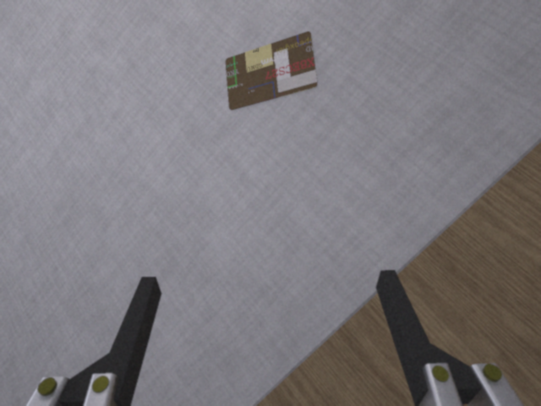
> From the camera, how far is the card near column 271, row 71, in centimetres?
Approximately 30.8 cm.
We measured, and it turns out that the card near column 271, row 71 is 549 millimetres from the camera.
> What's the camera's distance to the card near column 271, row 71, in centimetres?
54.9 cm.
